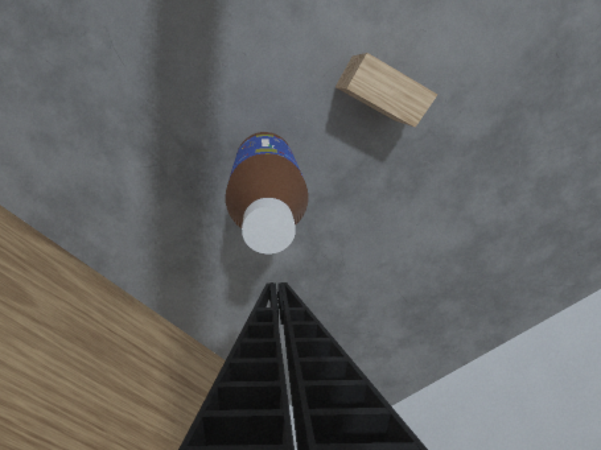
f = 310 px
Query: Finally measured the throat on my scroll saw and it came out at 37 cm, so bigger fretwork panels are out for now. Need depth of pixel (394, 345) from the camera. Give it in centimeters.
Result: 45.1
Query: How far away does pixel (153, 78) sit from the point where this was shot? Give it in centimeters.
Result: 26.5
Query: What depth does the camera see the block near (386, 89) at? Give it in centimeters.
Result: 26
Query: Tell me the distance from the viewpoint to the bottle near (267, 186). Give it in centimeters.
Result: 18.8
